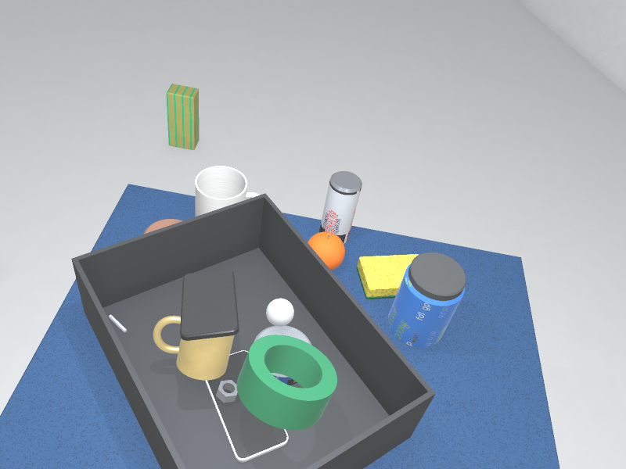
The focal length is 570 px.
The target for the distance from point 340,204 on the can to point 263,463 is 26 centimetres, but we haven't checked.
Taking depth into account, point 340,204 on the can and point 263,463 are 41.4 centimetres apart.
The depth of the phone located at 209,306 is 74.7 centimetres.
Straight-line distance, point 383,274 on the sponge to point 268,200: 22.5 centimetres.
